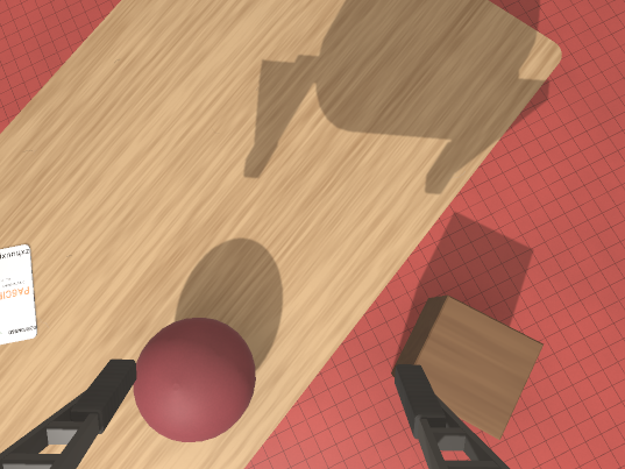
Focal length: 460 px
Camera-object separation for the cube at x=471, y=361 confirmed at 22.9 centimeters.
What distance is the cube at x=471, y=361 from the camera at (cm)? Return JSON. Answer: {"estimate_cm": 22.9}
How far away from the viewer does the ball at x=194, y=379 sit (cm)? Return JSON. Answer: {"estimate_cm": 22}
